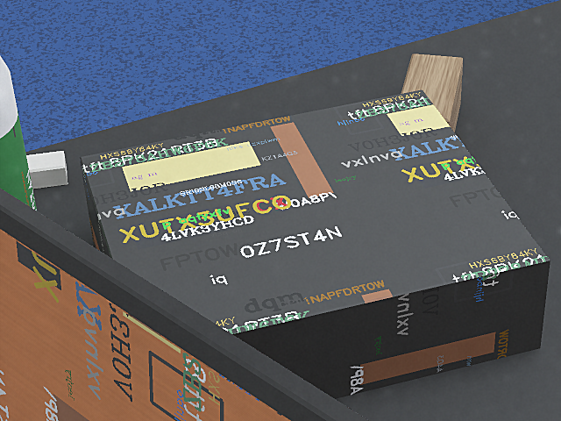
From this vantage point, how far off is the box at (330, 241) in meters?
0.658 metres
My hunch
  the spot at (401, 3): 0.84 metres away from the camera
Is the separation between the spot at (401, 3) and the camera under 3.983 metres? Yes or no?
Yes
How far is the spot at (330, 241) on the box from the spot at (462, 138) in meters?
0.212 metres
